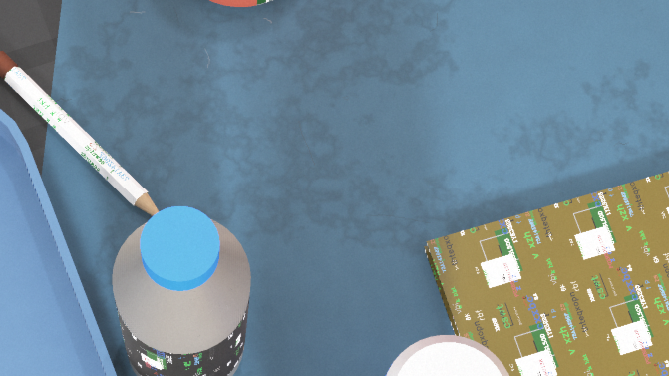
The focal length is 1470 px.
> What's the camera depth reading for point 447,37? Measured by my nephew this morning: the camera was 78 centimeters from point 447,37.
78 centimeters.
